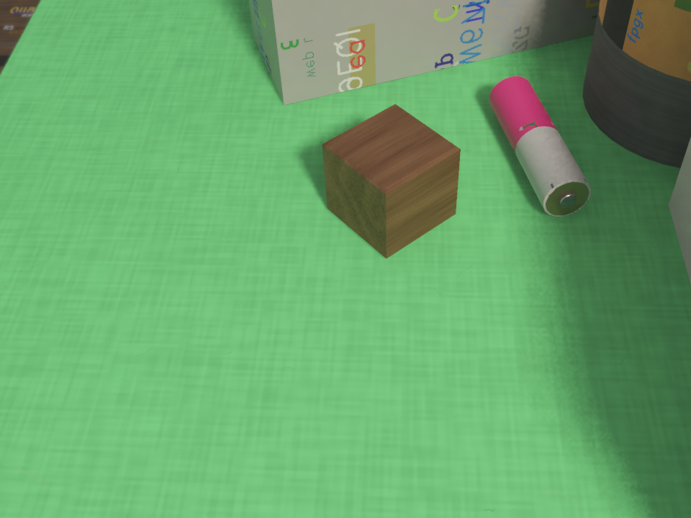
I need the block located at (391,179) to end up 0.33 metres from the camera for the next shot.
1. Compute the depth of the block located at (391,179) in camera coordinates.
0.29 metres
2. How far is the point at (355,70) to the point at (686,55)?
0.13 metres
